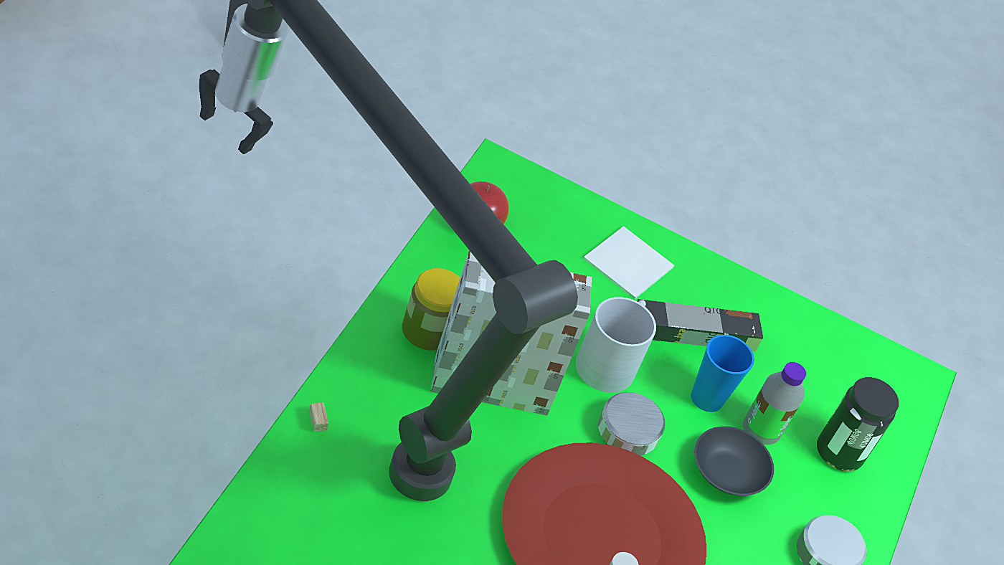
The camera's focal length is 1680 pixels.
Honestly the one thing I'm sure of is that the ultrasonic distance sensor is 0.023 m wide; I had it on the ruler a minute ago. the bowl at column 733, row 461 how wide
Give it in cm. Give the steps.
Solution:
Depth ≈ 222.3 cm
Edges: (704, 431), (762, 490)
Apparent span = √((762 - 704)² + (490 - 431)²) = 83 px
Physical span = depth × apparent span / focal length = 222.3 × 83 / 1680 = 11.0 cm
